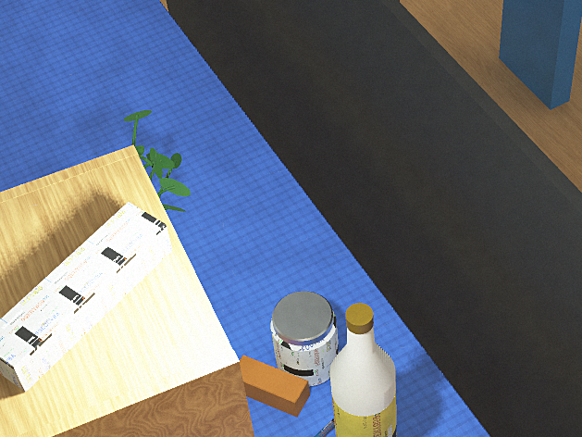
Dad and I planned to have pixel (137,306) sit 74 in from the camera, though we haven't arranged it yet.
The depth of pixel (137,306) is 42.8 in.
